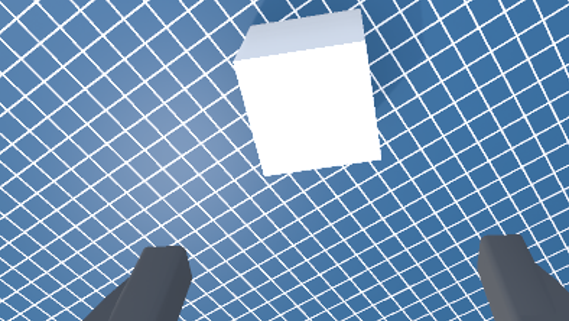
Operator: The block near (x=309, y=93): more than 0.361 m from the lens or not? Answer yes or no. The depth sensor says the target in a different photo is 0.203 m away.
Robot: no
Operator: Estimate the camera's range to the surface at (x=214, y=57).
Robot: 0.288 m
